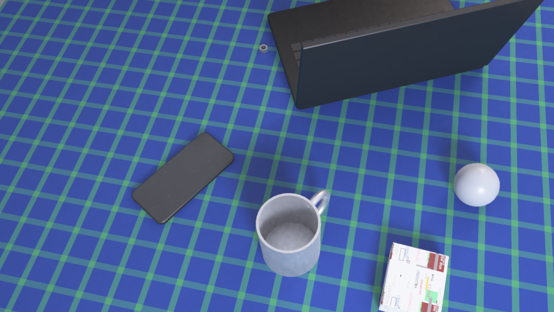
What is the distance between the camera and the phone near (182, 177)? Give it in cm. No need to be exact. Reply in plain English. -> It's 73cm away.
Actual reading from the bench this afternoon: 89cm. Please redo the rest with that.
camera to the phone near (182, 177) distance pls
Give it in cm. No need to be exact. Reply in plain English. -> Depth: 89cm.
